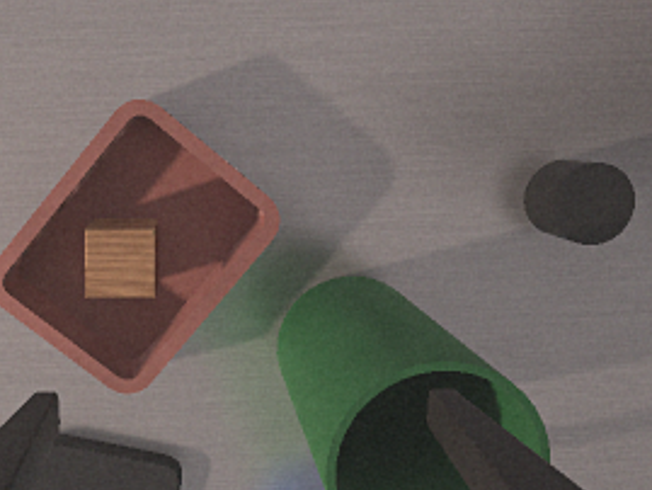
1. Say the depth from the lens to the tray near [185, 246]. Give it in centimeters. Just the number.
27.2
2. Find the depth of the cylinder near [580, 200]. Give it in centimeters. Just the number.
29
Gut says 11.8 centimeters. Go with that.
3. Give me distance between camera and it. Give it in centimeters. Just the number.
29
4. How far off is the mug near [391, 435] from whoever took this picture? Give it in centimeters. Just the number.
28.7
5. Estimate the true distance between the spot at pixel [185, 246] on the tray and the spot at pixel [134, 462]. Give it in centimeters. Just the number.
11
